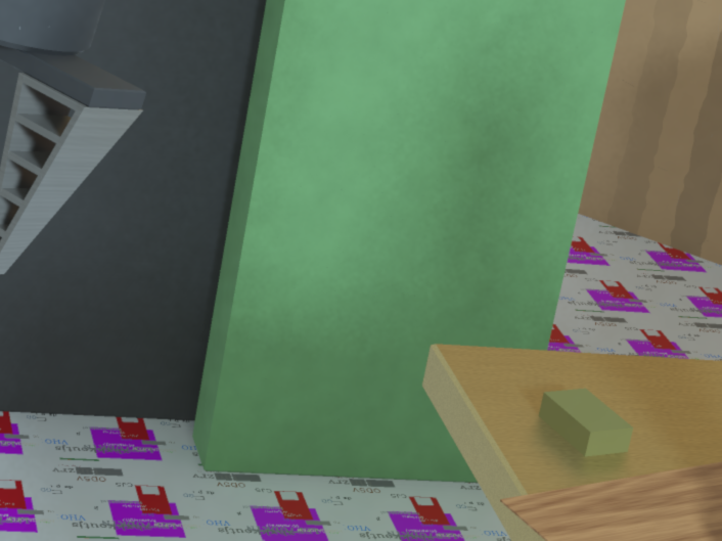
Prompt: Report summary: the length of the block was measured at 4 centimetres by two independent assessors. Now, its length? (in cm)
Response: It's 4 centimetres long.

